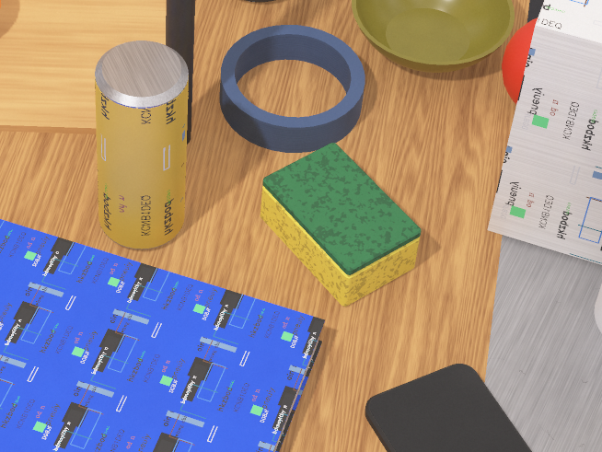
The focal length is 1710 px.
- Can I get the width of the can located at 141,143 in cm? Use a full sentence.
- The true width of the can located at 141,143 is 5.2 cm.
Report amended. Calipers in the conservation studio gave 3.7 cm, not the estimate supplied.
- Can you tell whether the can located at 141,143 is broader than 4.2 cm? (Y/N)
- N.
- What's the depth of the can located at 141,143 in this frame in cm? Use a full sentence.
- The depth of the can located at 141,143 is 69.5 cm.
